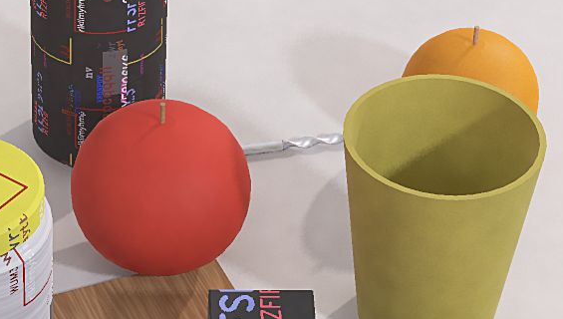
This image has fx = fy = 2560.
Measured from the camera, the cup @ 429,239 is 1.11 m away.
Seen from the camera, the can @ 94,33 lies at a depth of 1.21 m.
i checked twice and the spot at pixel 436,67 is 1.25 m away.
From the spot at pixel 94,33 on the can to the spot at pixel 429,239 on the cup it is 0.2 m.
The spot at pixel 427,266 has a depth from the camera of 1.13 m.
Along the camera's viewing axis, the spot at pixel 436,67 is 1.25 m out.
